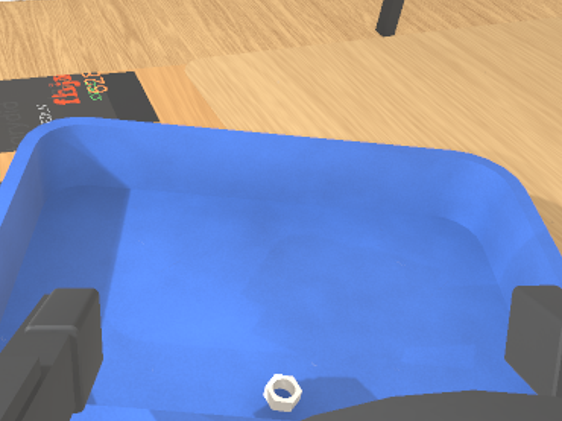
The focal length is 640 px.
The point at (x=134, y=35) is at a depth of 227.5 centimetres.
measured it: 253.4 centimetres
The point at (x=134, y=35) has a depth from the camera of 253.4 centimetres.
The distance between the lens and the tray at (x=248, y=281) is 25.7 centimetres.
